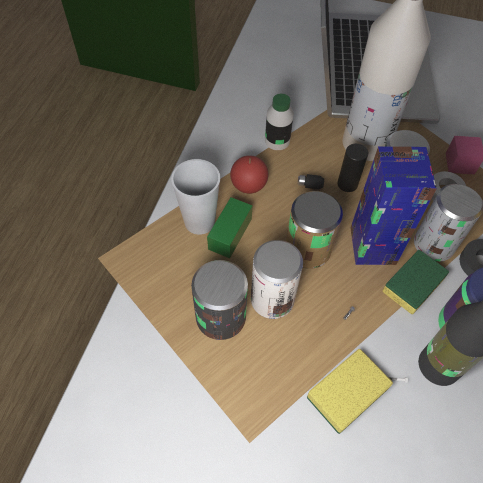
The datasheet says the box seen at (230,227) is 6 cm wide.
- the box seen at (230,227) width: 6 cm.
